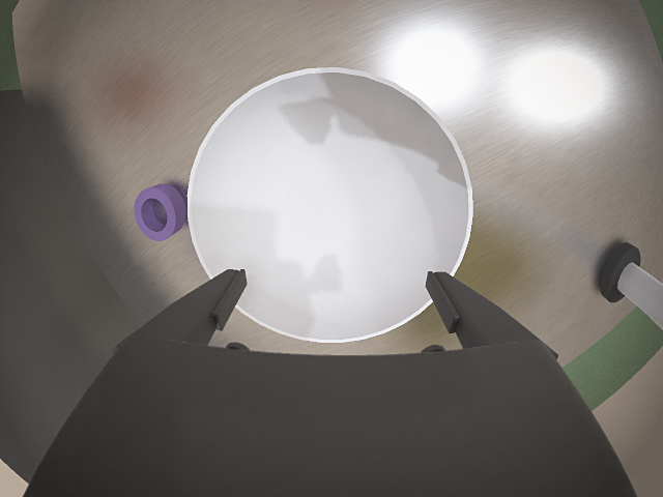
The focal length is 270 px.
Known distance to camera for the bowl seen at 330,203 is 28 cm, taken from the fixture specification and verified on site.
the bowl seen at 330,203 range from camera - 28 cm
